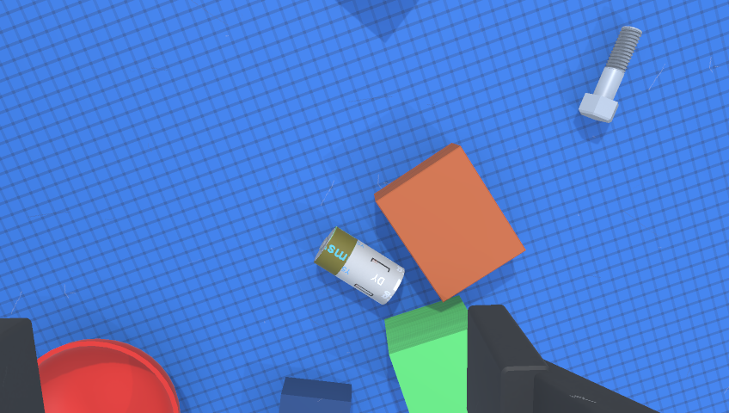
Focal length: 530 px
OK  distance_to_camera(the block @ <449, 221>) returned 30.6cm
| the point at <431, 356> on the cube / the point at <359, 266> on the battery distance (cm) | 6.5 |
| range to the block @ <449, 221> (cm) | 30.6 |
